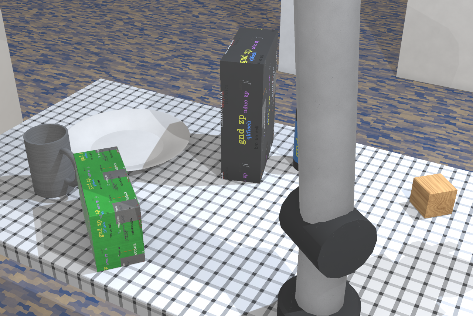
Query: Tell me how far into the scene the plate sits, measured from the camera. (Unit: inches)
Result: 44.9 inches.
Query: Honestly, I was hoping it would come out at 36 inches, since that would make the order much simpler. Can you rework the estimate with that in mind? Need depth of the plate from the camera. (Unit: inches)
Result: 44.9 inches.
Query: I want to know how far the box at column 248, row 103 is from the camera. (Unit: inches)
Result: 37.1 inches.
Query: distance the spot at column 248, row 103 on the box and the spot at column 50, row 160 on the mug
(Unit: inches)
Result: 12.5 inches.
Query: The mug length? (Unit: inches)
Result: 4.7 inches.
